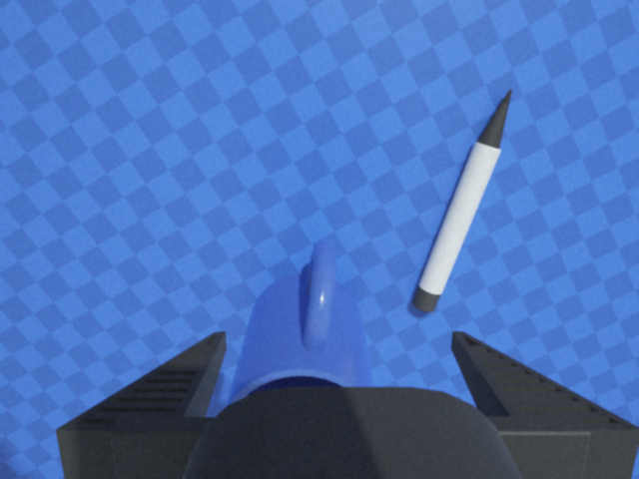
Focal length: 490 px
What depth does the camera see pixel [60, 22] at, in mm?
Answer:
235
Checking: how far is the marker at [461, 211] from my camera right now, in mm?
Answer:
253
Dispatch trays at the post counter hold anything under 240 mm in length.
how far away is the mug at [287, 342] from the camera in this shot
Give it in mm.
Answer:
208
